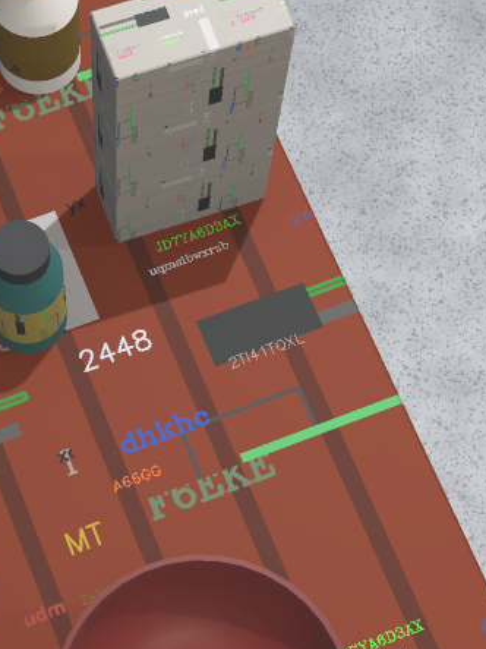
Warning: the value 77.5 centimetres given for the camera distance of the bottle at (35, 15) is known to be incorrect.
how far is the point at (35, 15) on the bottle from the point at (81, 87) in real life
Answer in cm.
8.2 centimetres.
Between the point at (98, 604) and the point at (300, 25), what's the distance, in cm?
103.9 centimetres.
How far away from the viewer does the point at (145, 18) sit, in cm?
79.5 centimetres.
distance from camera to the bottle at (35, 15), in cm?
91.1 centimetres.
